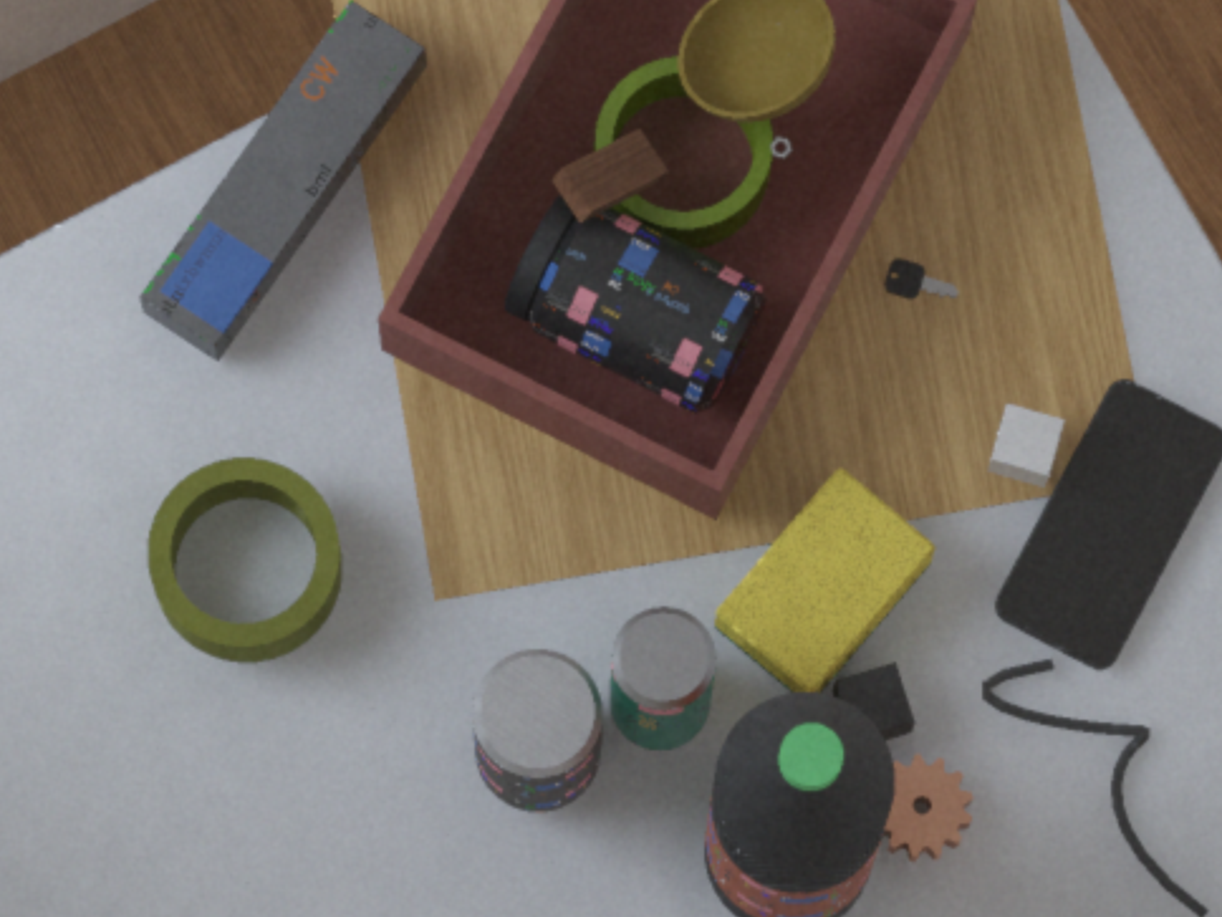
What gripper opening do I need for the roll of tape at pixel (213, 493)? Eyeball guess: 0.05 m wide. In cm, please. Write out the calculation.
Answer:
Depth ≈ 332.8 cm
Edges: (147, 559), (342, 559)
Size in pixels = 342 − 147 = 195 px
Focal length ≈ 6400 px
Real size = depth × size in pixels ÷ focal length = 332.8 × 195 ÷ 6400 = 10.1 cm
